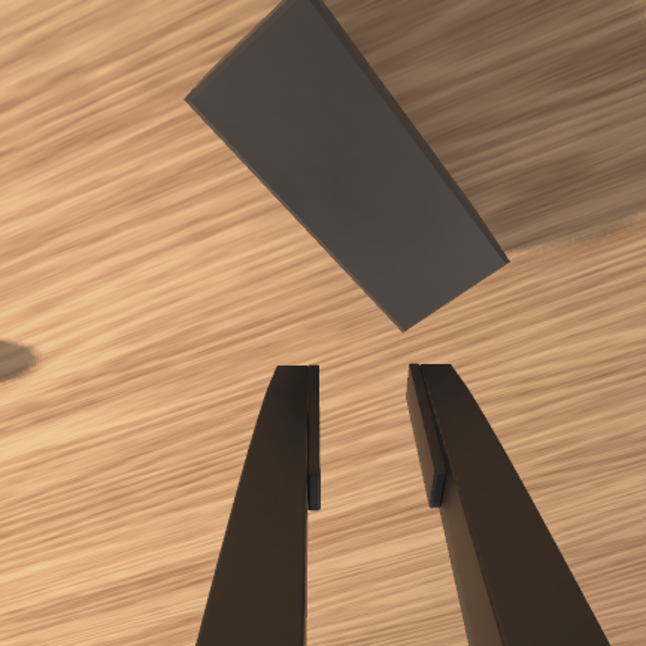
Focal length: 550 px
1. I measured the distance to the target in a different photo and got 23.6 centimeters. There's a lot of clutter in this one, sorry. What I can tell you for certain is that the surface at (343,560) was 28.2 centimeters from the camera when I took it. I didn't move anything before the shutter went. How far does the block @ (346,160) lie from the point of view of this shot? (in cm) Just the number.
12.8
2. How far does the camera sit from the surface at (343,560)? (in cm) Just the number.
28.2
